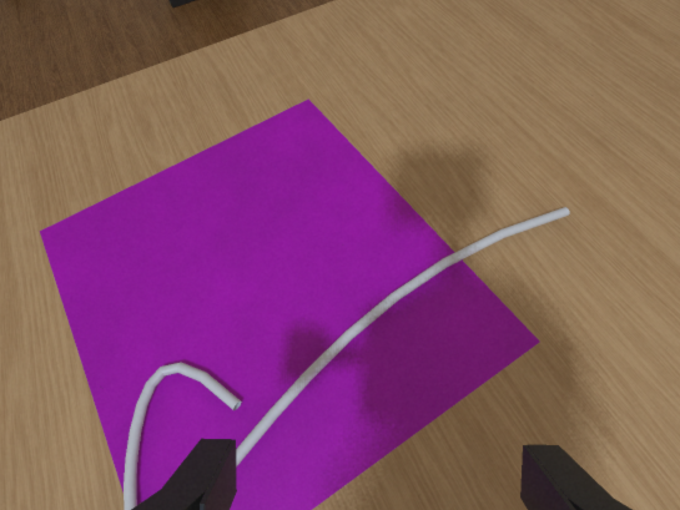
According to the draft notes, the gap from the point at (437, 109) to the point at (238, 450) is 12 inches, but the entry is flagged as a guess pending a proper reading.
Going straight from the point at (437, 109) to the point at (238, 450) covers 11 inches.
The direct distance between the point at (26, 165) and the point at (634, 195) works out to 17.8 inches.
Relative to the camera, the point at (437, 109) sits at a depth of 13.8 inches.
